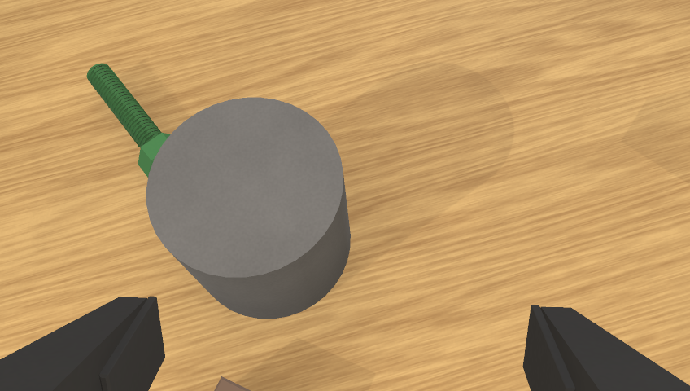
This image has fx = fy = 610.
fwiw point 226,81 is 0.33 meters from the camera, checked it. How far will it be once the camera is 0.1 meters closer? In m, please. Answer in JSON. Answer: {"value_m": 0.23}
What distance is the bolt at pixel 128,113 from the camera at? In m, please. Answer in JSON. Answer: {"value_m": 0.305}
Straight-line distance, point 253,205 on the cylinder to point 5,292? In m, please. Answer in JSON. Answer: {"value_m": 0.146}
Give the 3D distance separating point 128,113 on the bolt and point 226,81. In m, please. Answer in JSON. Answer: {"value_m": 0.055}
